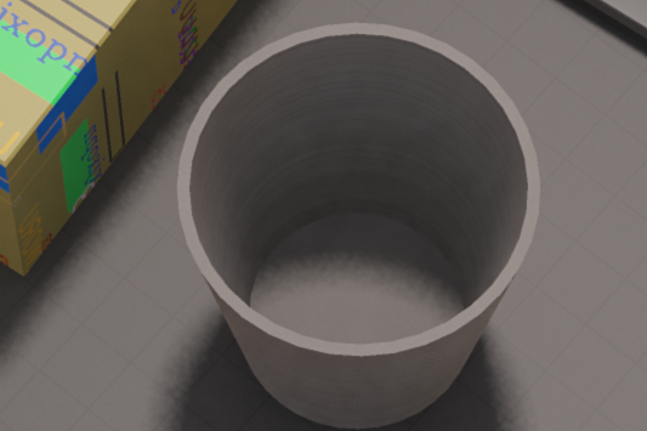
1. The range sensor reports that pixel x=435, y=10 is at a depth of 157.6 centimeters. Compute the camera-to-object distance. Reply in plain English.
The scene depth at pixel x=435, y=10 is 157.6 centimeters.
